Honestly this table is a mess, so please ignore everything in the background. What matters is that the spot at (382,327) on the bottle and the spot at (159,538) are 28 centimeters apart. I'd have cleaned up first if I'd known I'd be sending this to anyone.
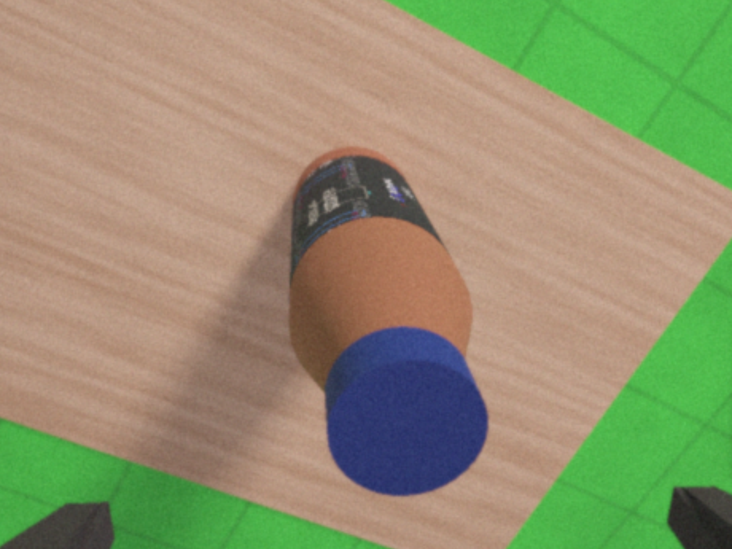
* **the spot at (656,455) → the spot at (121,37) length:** 35 centimeters
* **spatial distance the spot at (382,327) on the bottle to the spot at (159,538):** 28 centimeters
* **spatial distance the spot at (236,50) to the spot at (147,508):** 25 centimeters
